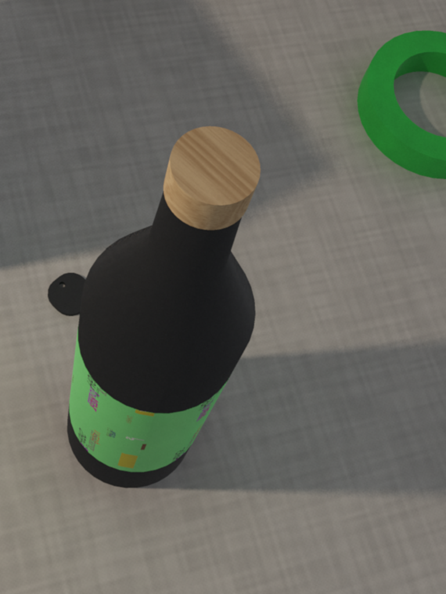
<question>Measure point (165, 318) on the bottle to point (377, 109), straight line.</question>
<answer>367 mm</answer>
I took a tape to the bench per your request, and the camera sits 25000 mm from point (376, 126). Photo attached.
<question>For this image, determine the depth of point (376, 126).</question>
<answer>I think there's been a mix-up: it looks like 690 mm, not 25000 mm.</answer>
